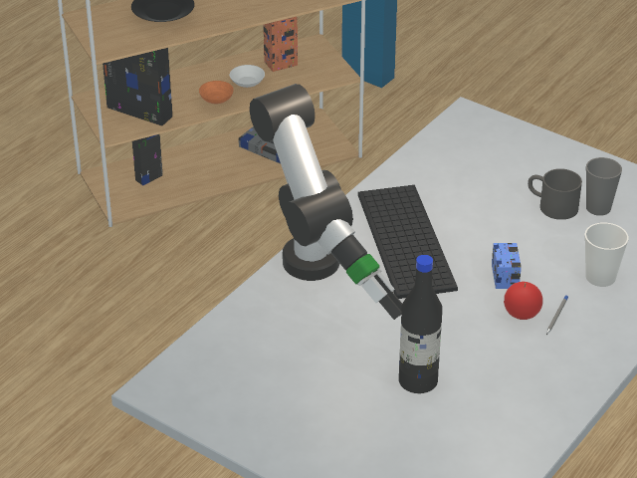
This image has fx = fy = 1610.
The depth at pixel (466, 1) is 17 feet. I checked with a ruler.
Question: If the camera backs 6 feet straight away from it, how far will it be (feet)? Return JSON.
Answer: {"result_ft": 23}

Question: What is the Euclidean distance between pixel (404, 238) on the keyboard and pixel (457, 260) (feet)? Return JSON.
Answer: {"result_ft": 0.3}

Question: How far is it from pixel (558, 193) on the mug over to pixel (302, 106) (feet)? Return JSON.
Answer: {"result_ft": 1.8}

